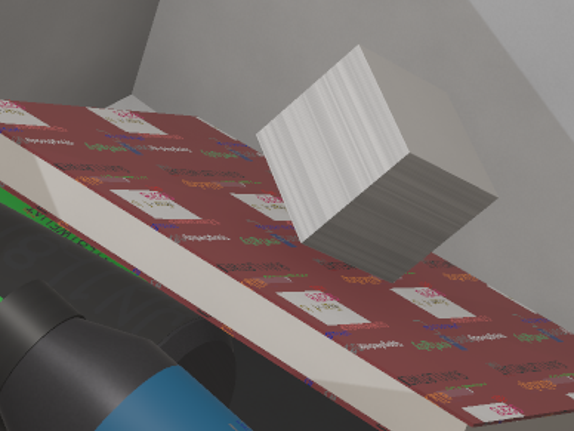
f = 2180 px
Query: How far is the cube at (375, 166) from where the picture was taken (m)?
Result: That's 0.558 m.
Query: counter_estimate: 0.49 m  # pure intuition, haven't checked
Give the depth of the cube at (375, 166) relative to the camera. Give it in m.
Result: Around 0.558 m.
